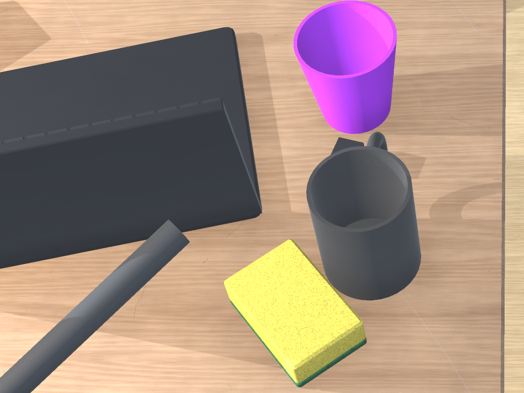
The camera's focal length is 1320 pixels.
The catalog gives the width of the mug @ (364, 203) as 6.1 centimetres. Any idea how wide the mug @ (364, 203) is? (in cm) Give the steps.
Actual span ≈ 6.1 cm (given)
So the width is 6.1 cm.
